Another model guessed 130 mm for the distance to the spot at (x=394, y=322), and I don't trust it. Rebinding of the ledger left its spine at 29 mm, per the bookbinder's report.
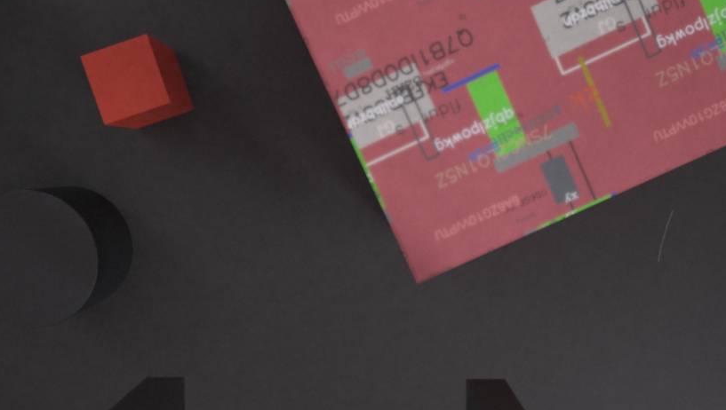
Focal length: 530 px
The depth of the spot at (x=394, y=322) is 199 mm.
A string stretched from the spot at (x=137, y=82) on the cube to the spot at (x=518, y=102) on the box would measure 122 mm.
